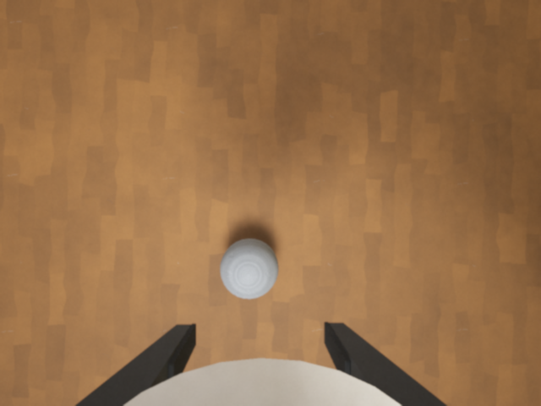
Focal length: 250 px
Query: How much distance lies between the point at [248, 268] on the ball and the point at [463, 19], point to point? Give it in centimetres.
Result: approx. 42.9 cm
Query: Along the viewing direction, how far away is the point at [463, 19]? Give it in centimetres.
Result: approx. 34 cm
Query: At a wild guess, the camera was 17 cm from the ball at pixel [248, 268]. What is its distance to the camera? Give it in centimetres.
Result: approx. 26 cm
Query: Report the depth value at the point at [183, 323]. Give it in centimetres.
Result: approx. 32.2 cm
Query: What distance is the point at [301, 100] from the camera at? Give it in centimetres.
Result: approx. 33.1 cm
